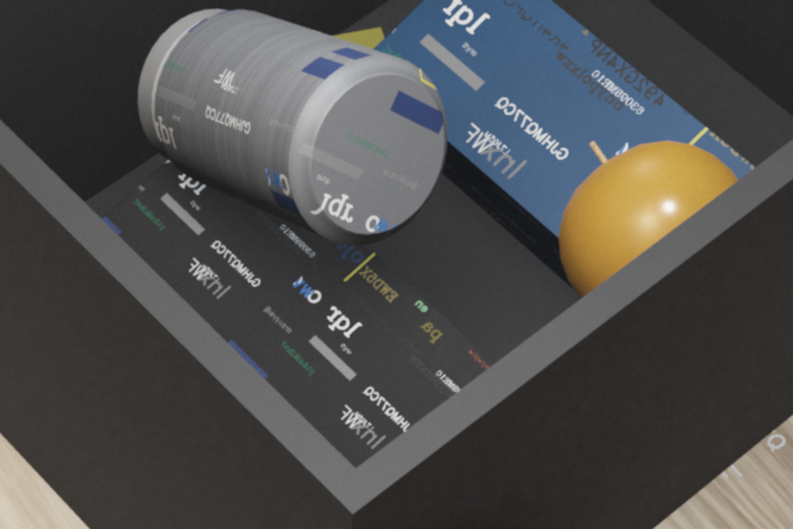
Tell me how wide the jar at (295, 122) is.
0.07 m
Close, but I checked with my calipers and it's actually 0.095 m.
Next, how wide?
0.095 m
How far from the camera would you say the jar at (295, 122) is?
1.17 m
